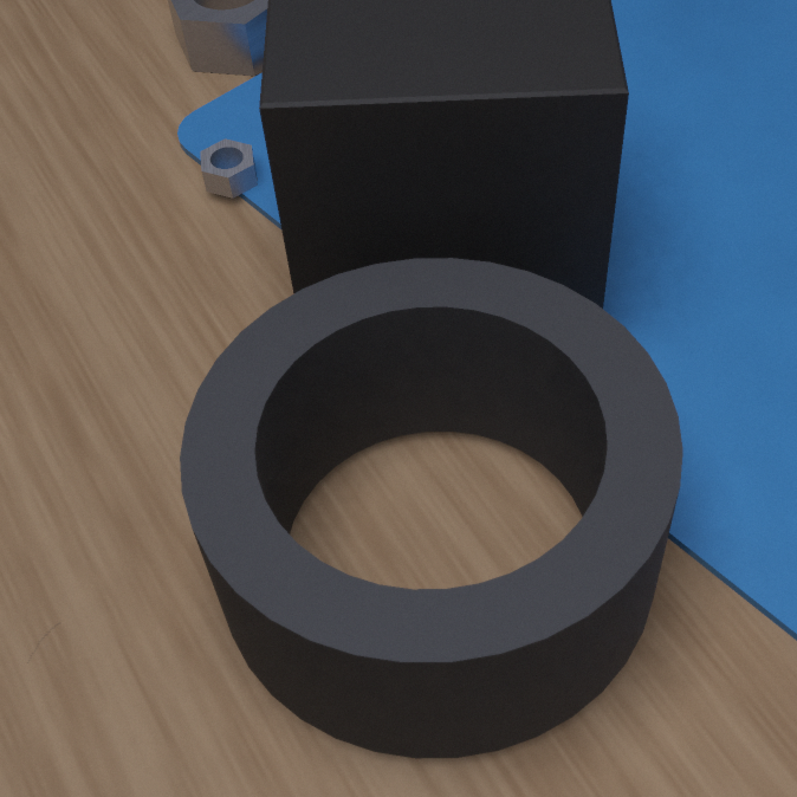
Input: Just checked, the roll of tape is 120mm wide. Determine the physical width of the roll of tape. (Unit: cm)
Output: 12 cm
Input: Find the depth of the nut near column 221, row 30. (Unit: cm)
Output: 45 cm
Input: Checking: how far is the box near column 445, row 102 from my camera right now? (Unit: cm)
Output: 29.9 cm
